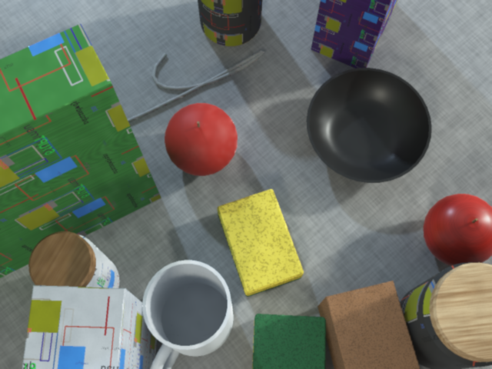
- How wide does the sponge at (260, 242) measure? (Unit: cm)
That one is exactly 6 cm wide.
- 6 cm
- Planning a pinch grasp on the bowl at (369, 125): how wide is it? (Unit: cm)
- about 12.6 cm
